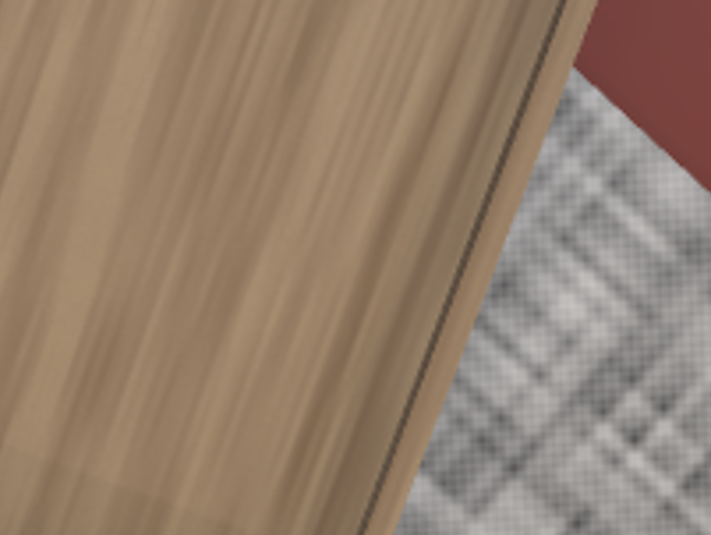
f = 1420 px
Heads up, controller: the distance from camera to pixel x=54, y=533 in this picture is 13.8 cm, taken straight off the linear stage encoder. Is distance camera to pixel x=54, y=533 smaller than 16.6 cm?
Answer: Yes.
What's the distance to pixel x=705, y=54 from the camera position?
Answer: 14 cm.
